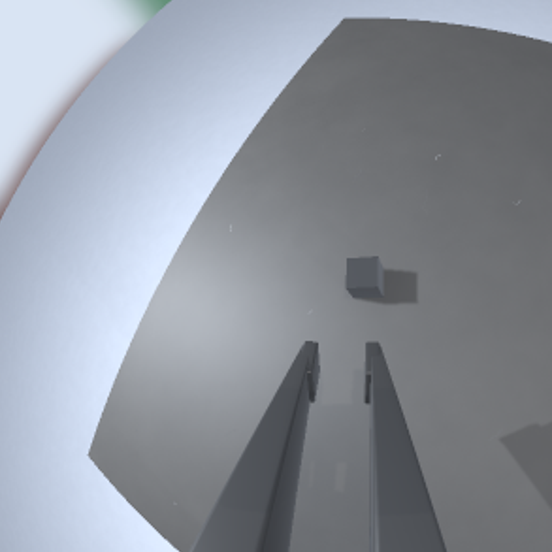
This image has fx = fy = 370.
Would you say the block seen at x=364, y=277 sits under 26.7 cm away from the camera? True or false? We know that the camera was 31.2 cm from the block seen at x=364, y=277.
false
